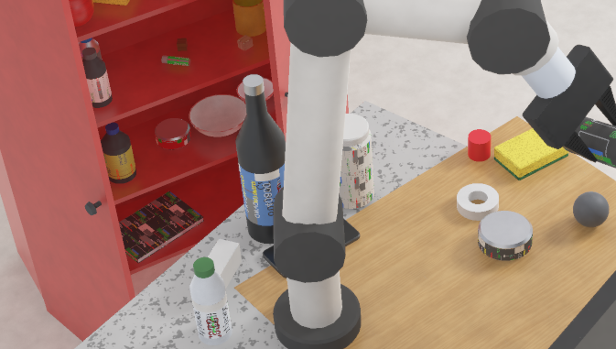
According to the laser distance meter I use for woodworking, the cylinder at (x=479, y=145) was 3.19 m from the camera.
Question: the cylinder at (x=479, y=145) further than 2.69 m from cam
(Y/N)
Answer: Y

